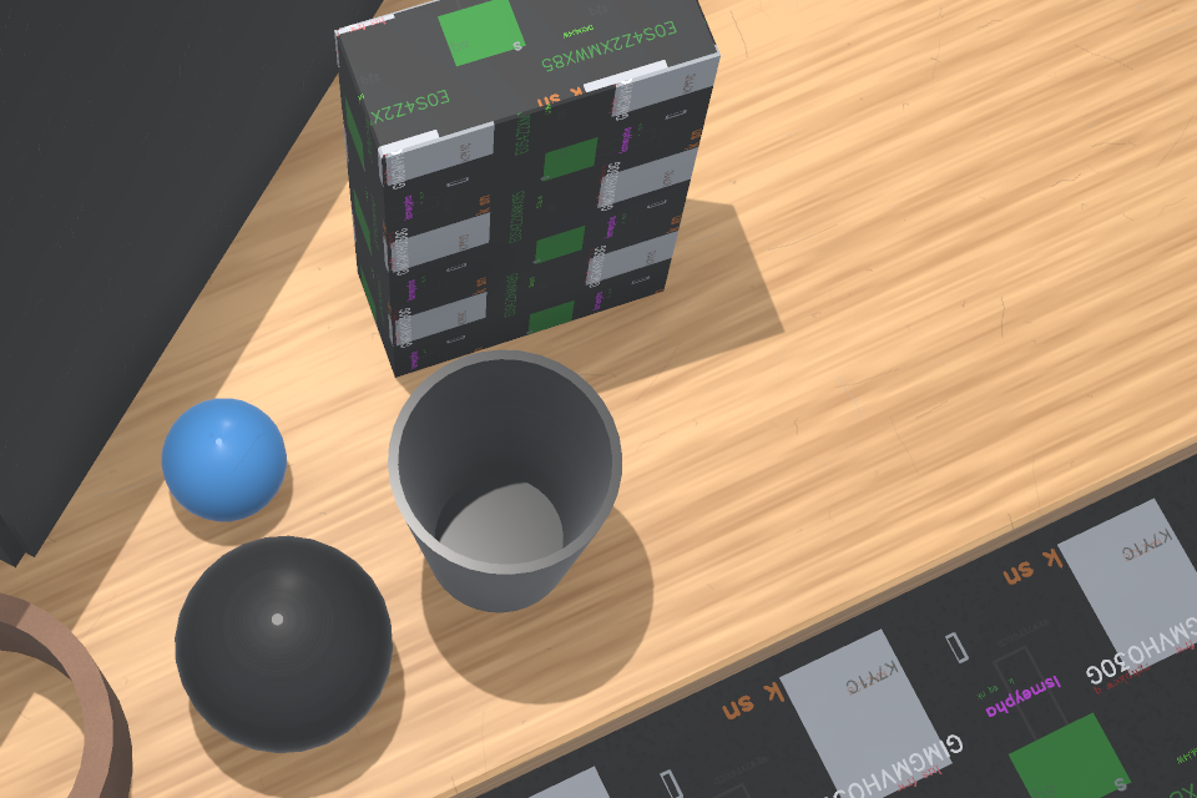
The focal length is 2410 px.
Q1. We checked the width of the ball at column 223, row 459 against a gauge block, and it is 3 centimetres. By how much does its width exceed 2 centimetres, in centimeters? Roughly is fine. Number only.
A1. 1

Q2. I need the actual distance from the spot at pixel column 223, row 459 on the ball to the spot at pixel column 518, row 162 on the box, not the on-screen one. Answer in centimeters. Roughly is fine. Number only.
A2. 12

